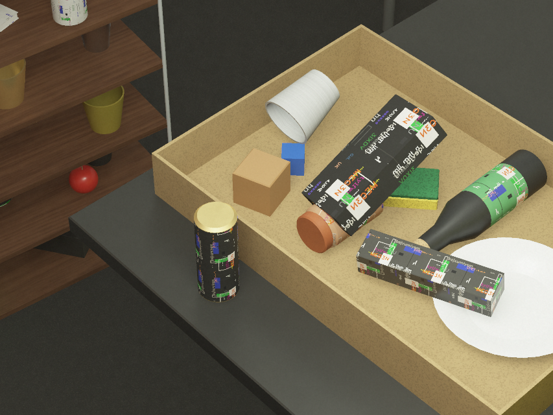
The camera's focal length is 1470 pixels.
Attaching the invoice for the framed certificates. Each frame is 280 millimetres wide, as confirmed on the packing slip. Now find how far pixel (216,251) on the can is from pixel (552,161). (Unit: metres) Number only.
0.49

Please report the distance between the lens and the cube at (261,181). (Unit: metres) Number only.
1.93

